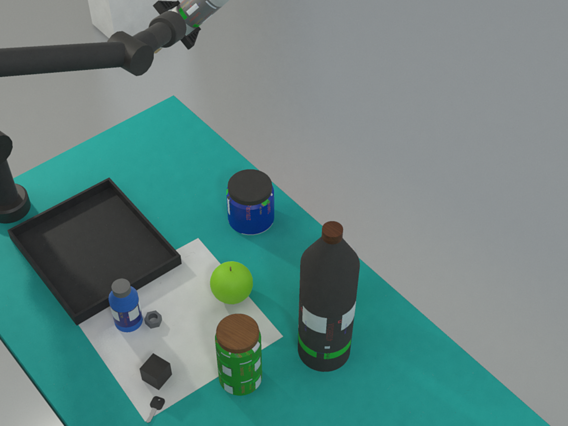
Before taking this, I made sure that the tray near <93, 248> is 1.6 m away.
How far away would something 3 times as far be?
4.8 m
